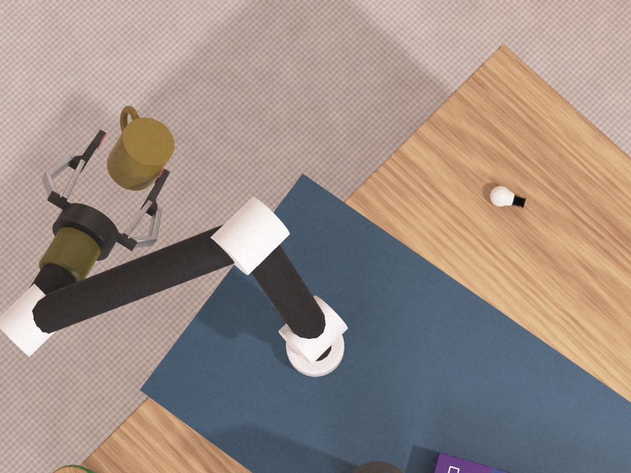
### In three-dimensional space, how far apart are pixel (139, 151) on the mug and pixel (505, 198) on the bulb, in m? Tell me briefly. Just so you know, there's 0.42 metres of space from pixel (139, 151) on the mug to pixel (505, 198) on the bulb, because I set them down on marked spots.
0.42 metres

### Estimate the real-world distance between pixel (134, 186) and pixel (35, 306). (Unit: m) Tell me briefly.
Straight line: 0.21 metres.

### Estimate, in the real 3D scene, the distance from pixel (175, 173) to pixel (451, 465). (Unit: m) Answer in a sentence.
It comes to 0.83 metres.

